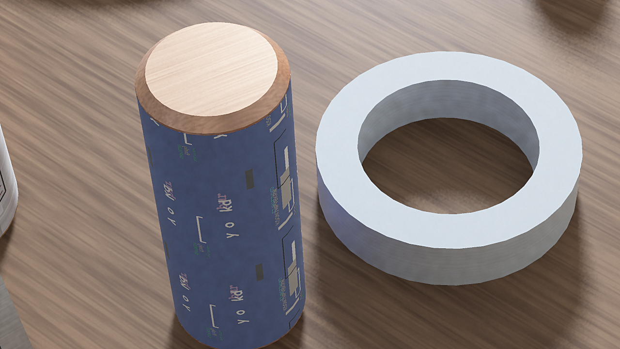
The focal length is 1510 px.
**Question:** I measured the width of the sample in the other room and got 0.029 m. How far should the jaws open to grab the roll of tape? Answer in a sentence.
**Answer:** The width of the roll of tape is 0.108 m.

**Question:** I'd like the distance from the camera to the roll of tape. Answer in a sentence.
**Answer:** The depth of the roll of tape is 0.6 m.

